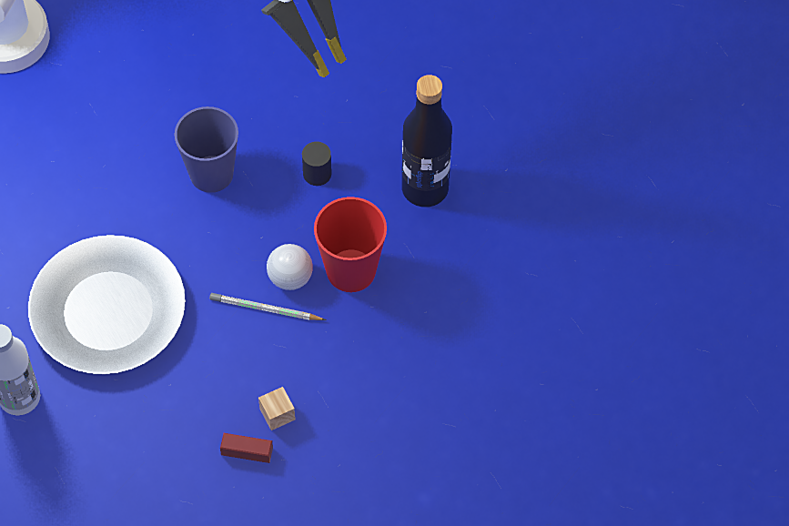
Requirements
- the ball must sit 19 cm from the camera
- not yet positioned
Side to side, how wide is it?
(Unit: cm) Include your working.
Depth ≈ 254.3 cm
Edges: (267, 267), (312, 267)
Apparent size = 312 - 267 = 45 px
Focal length ≈ 2080 px
Real size = depth * apparent size / focal length = 254.3 * 45 / 2080 = 5.5 cm
